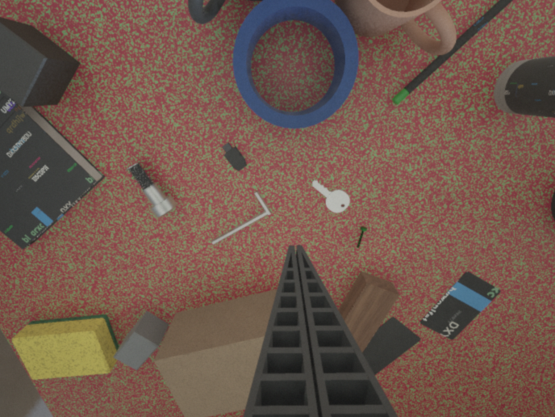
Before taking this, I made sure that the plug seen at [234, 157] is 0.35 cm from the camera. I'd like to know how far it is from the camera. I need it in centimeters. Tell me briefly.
Roughly 30.9 cm. The 0.35 cm figure must have the wrong number or unit.
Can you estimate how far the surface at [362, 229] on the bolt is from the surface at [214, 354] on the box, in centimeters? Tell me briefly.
About 19.7 cm.
